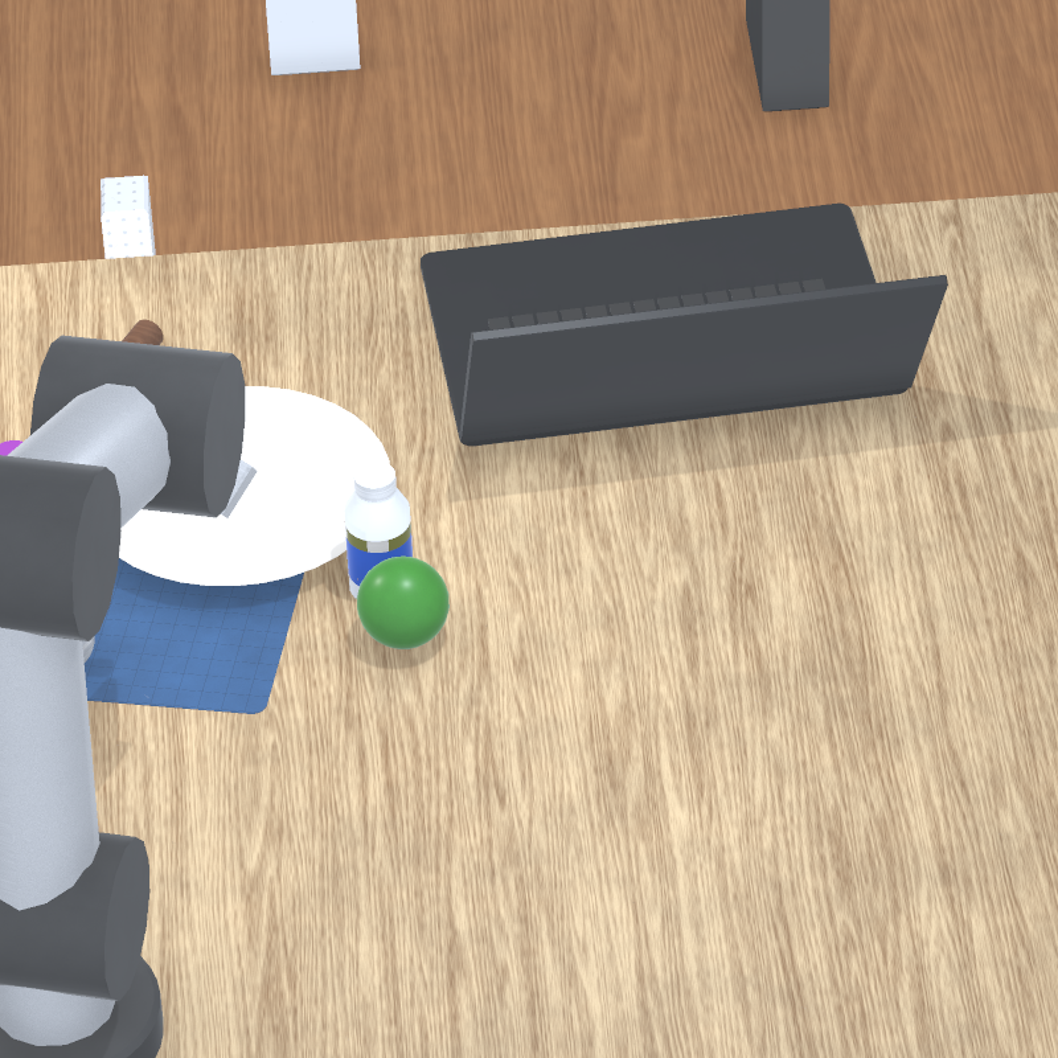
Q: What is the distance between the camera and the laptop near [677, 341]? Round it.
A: 360 centimetres
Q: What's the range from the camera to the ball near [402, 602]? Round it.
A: 354 centimetres
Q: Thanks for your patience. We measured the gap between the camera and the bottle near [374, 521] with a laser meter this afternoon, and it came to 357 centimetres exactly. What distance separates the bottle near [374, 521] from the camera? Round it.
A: 357 centimetres
